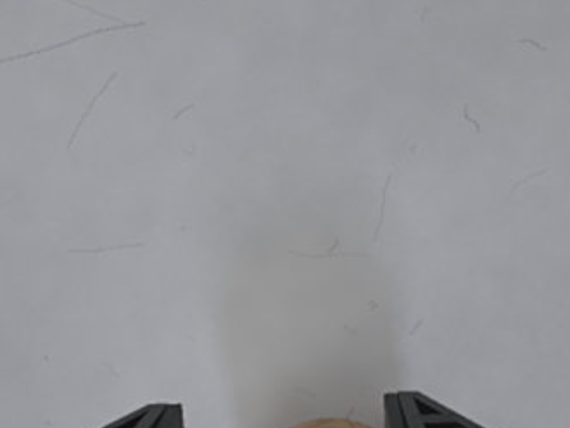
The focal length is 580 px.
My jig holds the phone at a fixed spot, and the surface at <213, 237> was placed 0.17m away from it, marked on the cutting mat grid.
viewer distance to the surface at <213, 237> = 0.17m
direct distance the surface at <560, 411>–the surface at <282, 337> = 0.09m
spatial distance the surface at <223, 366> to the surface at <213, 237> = 0.04m
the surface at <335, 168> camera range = 0.16m
